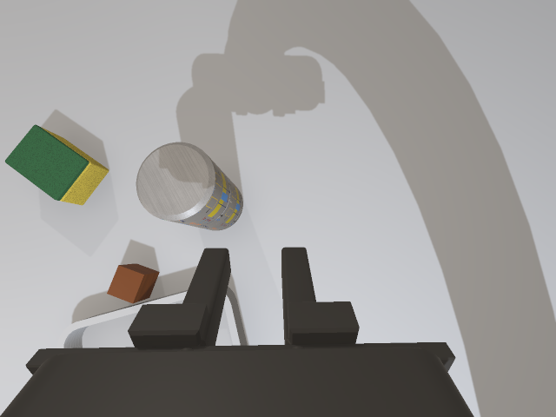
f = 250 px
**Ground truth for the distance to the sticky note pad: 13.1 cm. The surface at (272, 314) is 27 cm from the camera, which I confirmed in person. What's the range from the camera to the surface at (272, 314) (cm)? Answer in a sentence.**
The camera is 27 centimetres from the surface at (272, 314).

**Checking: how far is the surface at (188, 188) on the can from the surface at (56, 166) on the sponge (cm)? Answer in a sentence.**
It comes to 20.3 centimetres.

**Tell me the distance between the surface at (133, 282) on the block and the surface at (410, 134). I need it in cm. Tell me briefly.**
34.9 centimetres

